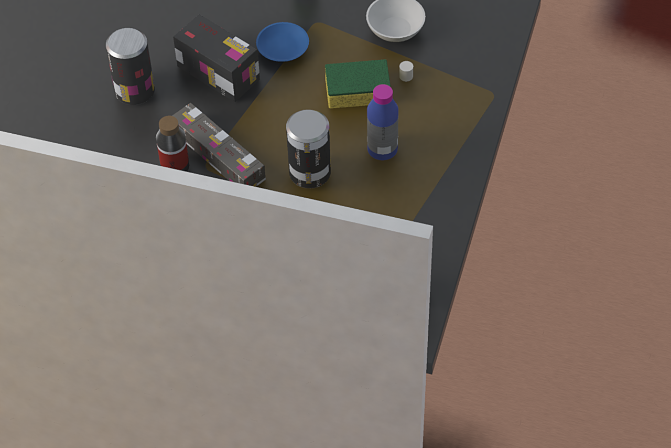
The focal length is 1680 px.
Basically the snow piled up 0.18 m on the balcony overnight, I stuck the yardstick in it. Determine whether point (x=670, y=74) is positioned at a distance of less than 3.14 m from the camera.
No.
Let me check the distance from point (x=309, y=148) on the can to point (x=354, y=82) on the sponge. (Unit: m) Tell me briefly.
It comes to 0.21 m.
